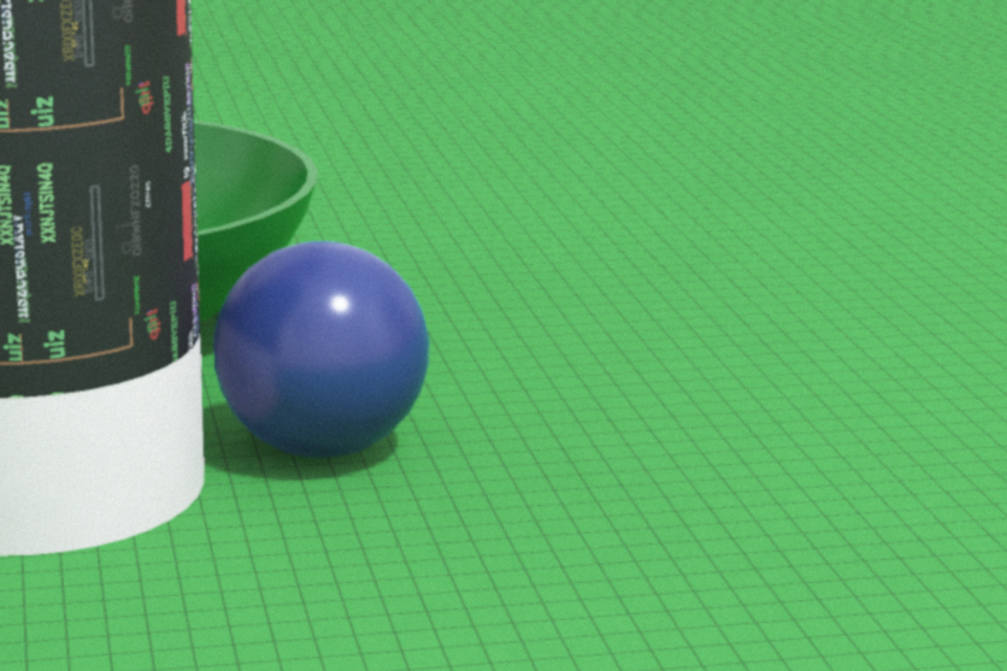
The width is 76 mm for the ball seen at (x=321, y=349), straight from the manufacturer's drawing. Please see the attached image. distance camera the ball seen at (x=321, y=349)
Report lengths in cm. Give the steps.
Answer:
True size = 7.6 cm (as stated)
Edges: (245, 274), (397, 425)
Apparent size = √((397 − 245)² + (425 − 274)²) = 214 px
Focal length ≈ 2250 px
Distance from the camera = focal length × true size / apparent size = 2250 × 7.6 / 214 = 79.9 cm
